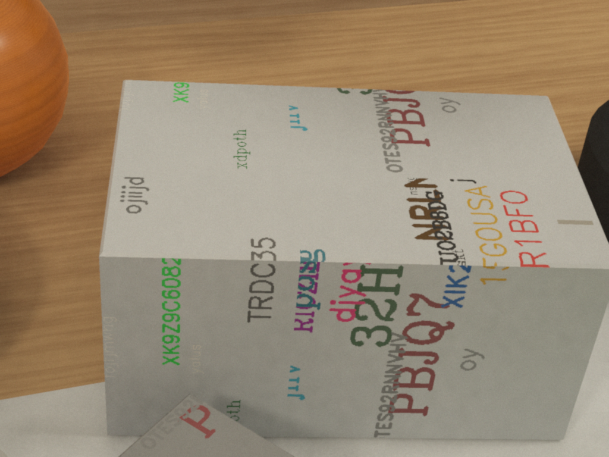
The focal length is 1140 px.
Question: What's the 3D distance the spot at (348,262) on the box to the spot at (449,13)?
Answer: 273 mm

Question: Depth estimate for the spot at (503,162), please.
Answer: 312 mm

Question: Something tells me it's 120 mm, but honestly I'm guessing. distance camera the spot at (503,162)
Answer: 312 mm

